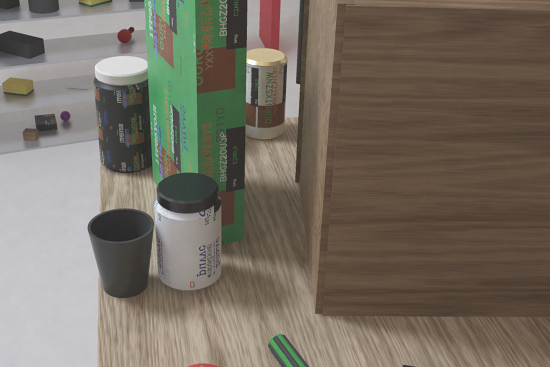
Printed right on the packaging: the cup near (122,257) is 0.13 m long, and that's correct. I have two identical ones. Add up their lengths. 0.26 m.
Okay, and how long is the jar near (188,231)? Around 0.175 m.
